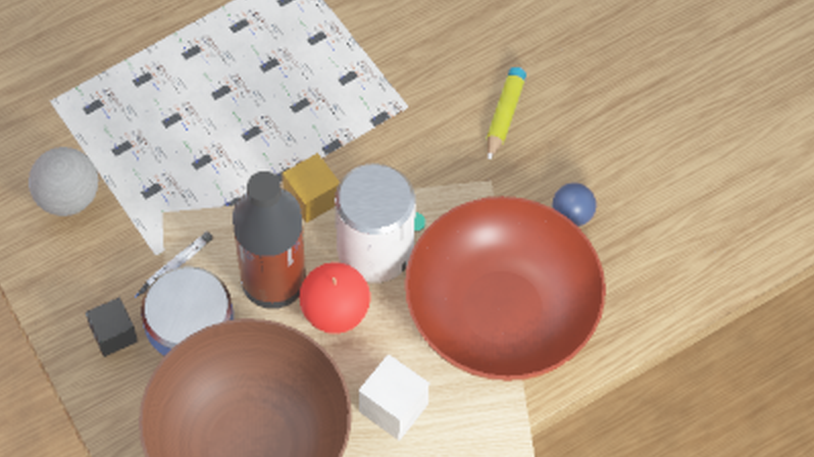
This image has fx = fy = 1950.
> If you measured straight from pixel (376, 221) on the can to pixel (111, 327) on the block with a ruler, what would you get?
0.27 m.
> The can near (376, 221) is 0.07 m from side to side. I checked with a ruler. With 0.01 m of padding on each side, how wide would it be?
0.09 m.
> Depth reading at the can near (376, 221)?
1.8 m.
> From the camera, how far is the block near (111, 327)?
1.83 m.
